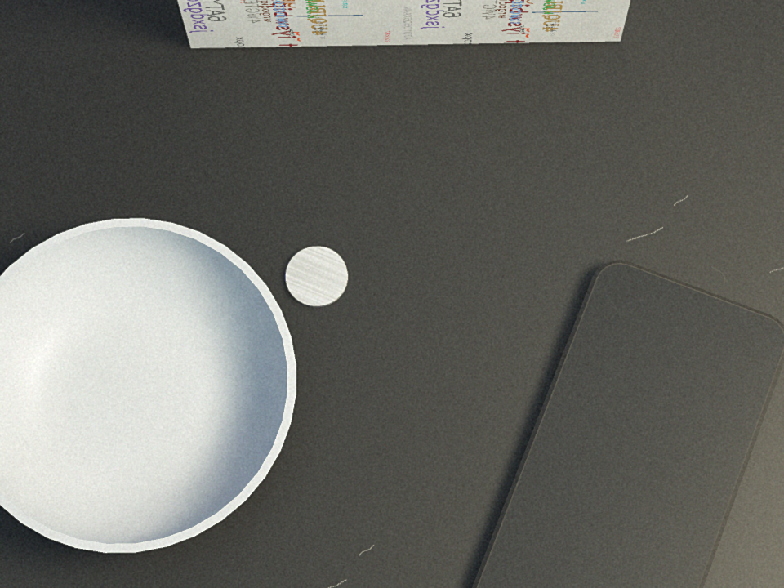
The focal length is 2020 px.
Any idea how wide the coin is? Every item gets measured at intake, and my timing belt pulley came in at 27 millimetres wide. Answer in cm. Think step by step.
Depth: about 73.1 cm
Opposite edges: (285, 276), (347, 276)
Apparent size = 347 - 285 = 62 px
Actual size = depth * apparent size / focal length = 73.1 * 62 / 2020 = 2.2 cm
